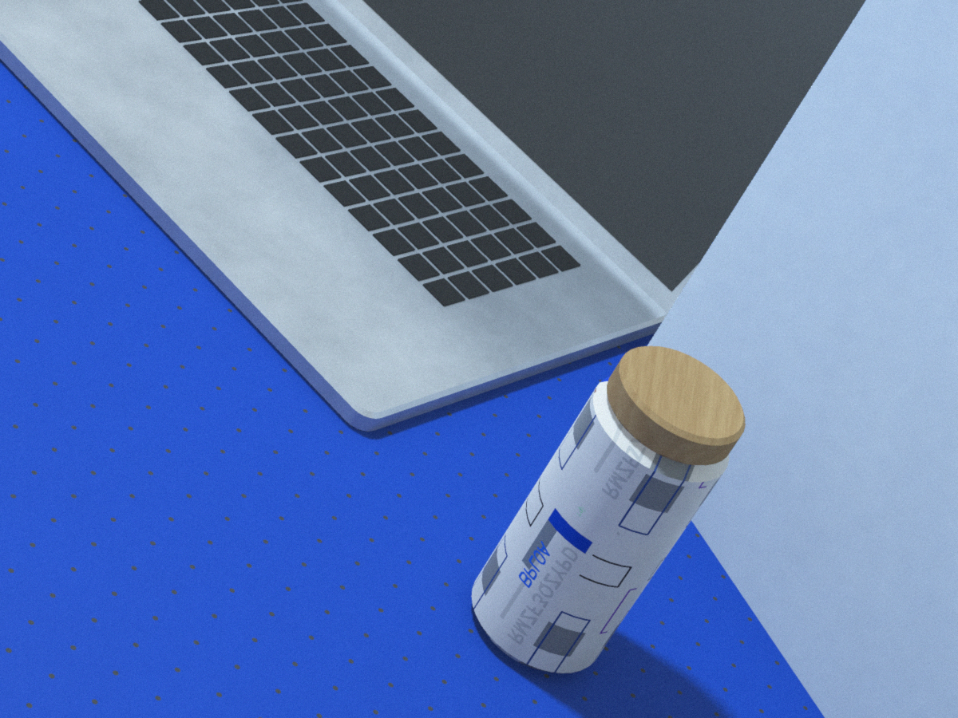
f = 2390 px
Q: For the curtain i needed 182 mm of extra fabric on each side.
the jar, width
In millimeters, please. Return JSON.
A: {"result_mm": 60}
